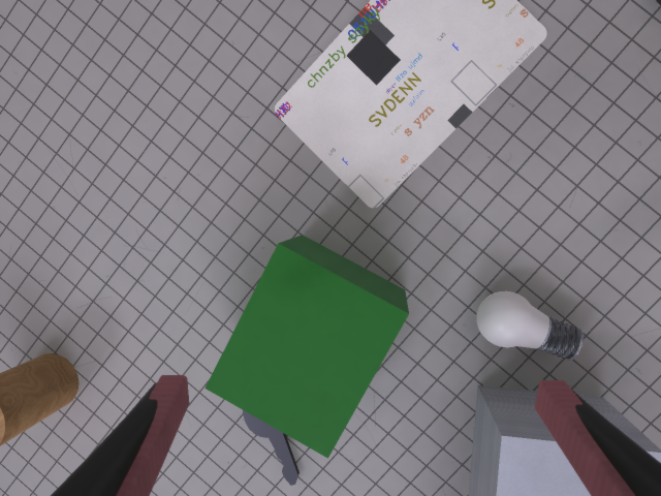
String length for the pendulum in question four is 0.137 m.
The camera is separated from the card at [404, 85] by 0.172 m.
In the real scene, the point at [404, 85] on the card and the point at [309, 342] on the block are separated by 0.097 m, point to point.
